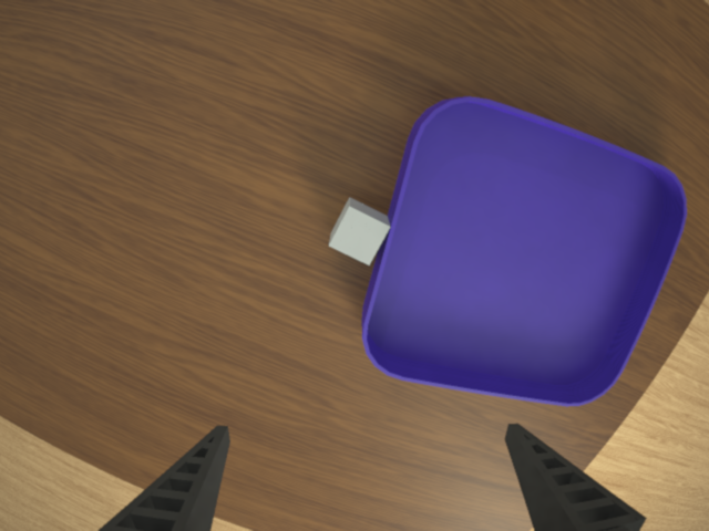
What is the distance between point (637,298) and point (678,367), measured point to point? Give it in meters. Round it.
around 1.43 m
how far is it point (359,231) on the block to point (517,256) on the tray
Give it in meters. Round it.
around 0.16 m
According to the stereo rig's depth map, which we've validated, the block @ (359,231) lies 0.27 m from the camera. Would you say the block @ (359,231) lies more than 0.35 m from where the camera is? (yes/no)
no
